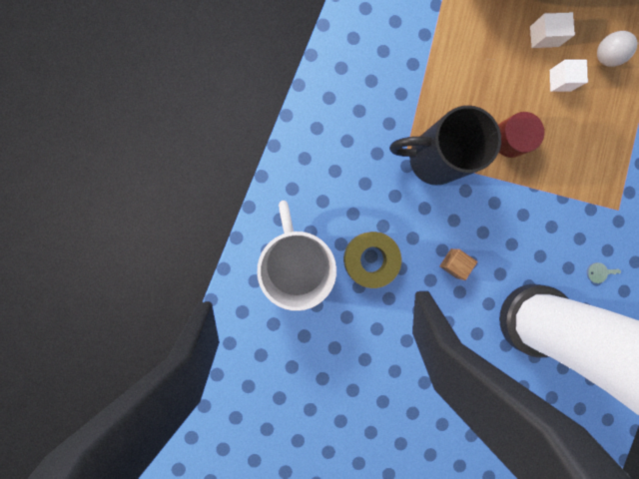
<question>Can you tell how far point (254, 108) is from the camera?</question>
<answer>128.3 centimetres</answer>
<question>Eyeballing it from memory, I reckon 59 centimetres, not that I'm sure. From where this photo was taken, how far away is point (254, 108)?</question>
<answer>128.3 centimetres</answer>
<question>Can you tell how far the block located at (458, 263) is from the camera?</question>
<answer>45.7 centimetres</answer>
